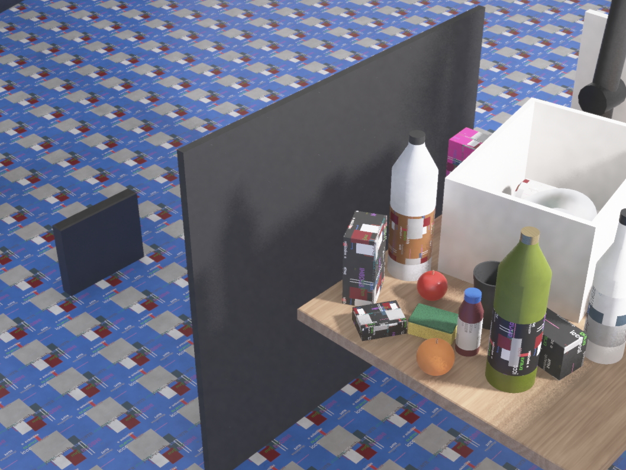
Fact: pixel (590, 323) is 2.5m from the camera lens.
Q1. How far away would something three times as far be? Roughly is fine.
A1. That would be 7.5m.

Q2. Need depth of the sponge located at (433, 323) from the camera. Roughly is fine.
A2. The sponge located at (433, 323) is at a depth of 2.6m.

